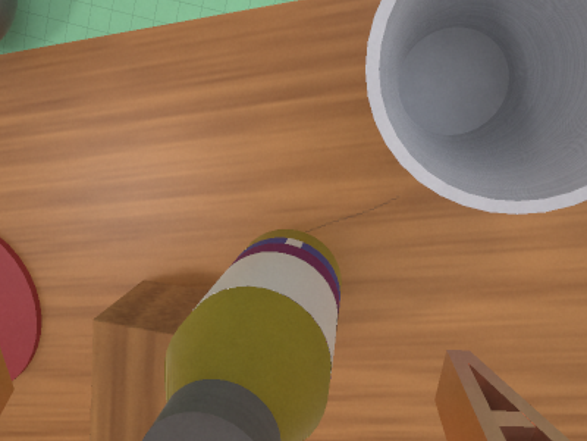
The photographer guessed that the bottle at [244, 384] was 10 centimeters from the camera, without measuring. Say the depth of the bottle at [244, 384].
Relative to the camera, the bottle at [244, 384] sits at a depth of 11.8 centimeters.
